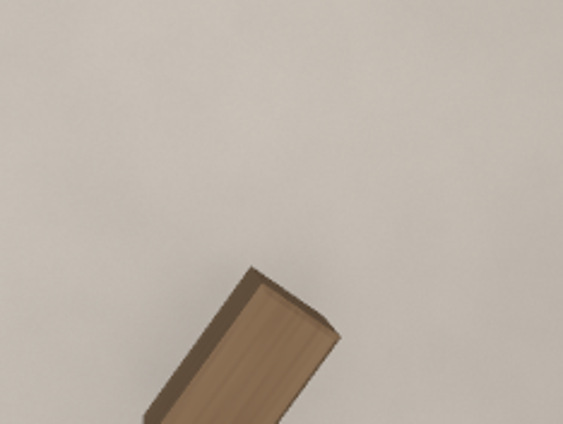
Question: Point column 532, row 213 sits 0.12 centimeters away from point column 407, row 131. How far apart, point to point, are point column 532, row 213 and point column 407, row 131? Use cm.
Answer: That 0.12 centimeters doesn't fit this picture. I'd estimate 3.7 centimeters.

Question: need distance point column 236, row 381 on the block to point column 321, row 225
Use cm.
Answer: ~4.2 centimeters

